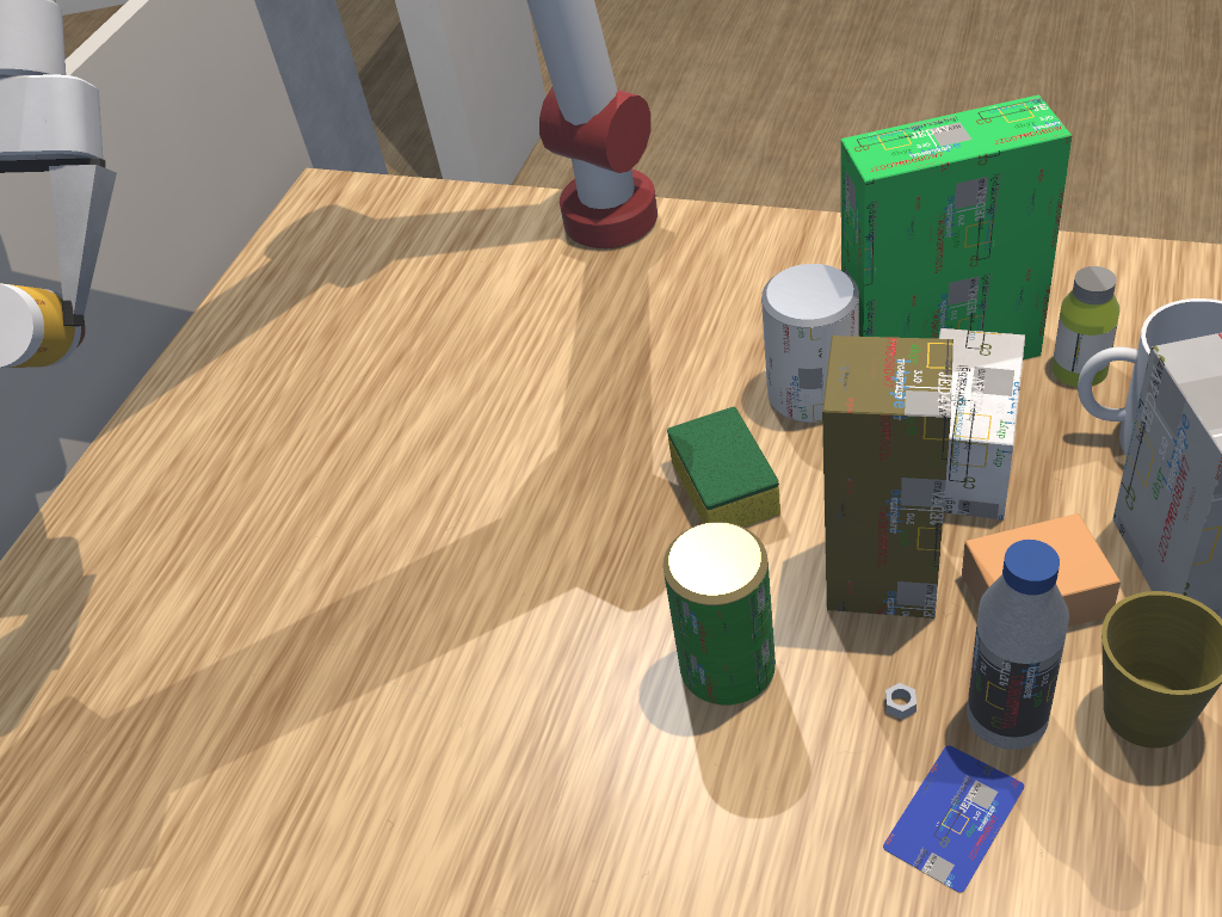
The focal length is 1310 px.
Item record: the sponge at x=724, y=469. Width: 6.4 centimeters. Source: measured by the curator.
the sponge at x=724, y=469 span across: 6.4 centimeters
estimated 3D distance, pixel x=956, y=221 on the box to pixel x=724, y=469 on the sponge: 24.8 centimeters
